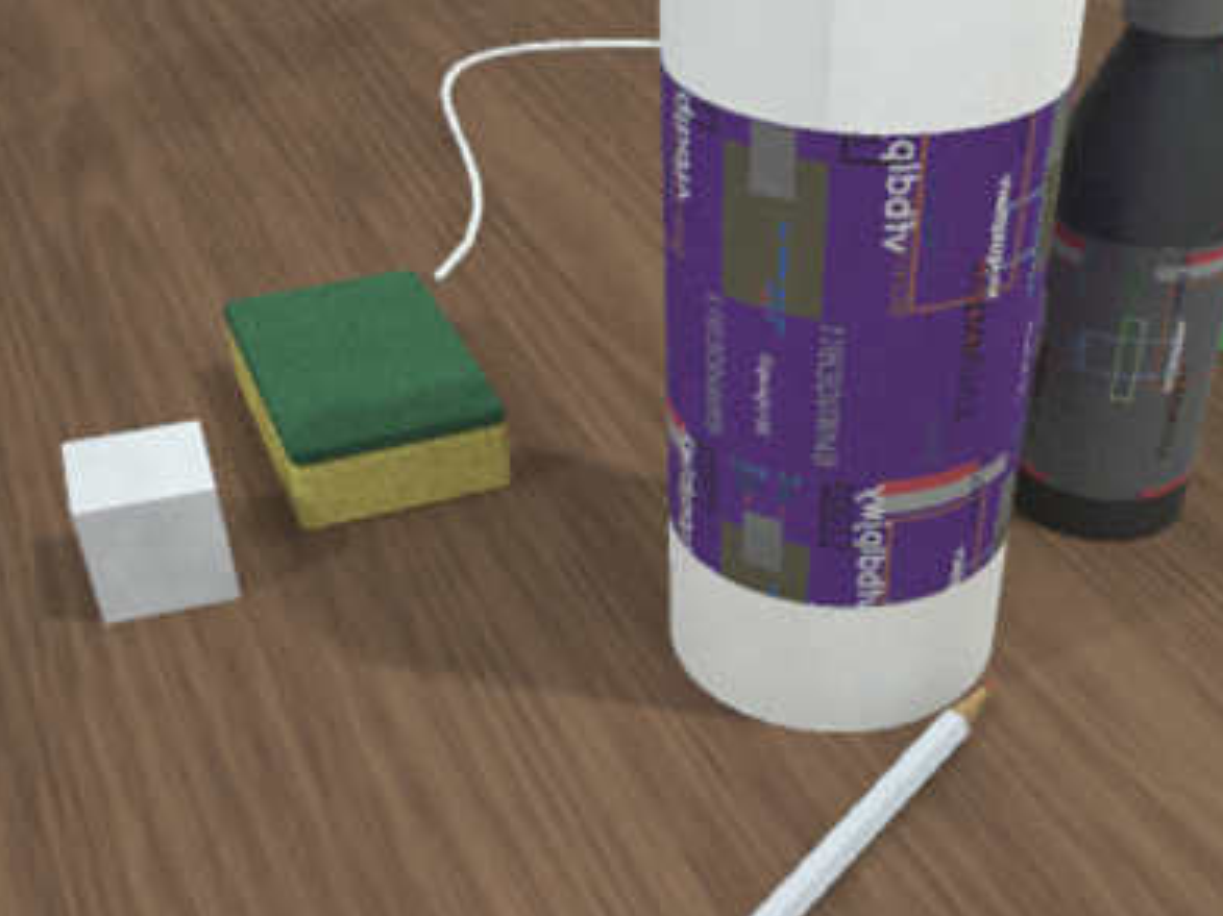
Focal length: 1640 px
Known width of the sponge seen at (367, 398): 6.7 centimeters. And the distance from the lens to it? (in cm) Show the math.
Physical size = 6.7 cm, as given
Edge pixels: (256, 419), (479, 369)
Apparent size = √((479 - 256)² + (419 - 369)²) = 229 px
Distance = focal length × physical size / apparent size = 1640 × 6.7 / 229 = 48.0 cm
